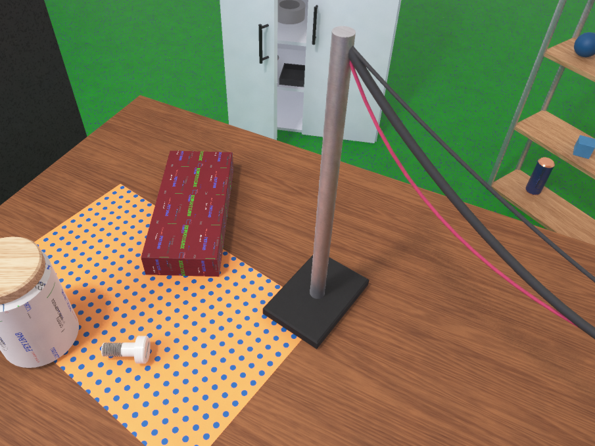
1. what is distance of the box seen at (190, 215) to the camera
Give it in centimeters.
about 71.3 centimetres
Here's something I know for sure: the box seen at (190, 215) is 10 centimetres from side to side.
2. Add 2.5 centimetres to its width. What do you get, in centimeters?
12.5 centimetres
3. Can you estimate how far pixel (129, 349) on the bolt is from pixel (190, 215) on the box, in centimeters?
about 20 centimetres
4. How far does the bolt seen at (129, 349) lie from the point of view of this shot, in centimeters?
about 59 centimetres
